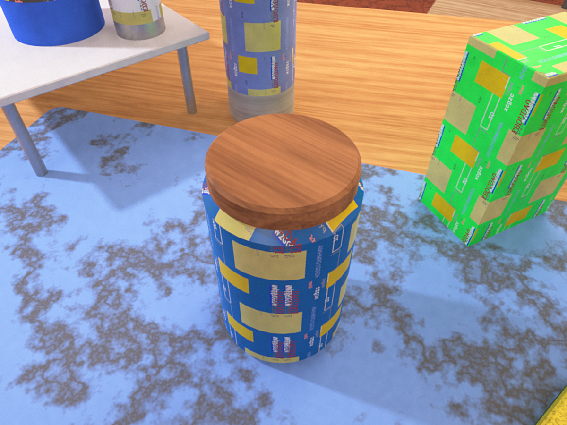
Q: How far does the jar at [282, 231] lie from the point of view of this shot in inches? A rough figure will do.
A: Roughly 8 in.
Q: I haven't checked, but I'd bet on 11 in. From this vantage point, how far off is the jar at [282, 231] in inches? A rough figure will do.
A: Roughly 8 in.
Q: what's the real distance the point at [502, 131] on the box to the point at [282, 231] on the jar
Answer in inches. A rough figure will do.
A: Roughly 8 in.
